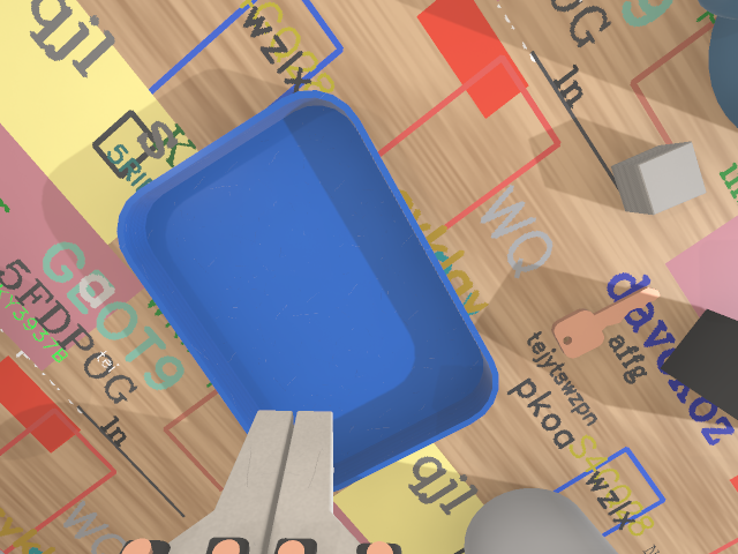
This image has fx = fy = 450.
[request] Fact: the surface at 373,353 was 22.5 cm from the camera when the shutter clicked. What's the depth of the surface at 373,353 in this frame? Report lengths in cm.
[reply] 22.5
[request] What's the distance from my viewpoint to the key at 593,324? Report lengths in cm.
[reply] 21.9
